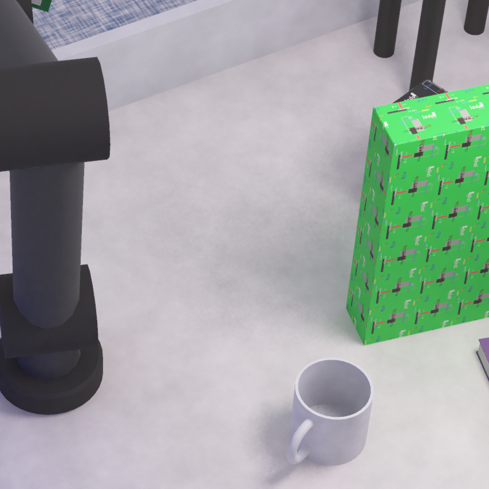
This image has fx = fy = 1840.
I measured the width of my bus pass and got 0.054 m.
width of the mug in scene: 0.08 m.
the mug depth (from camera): 1.96 m.
